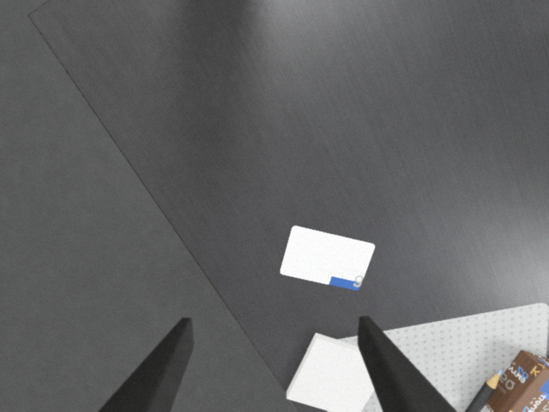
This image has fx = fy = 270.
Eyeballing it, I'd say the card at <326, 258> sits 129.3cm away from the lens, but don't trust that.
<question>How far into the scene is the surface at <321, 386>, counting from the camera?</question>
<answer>31.5cm</answer>
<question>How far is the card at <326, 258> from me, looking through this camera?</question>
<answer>28.1cm</answer>
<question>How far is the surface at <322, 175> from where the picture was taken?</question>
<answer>25.9cm</answer>
